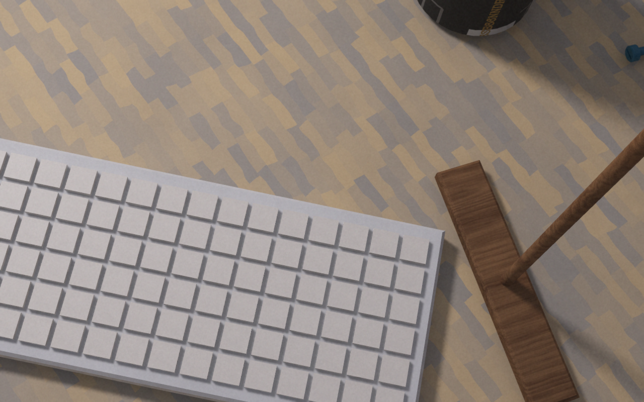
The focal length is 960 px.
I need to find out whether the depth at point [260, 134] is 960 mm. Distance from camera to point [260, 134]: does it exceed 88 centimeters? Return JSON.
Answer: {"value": false}
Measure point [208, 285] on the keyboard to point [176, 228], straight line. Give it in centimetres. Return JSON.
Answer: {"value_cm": 4}
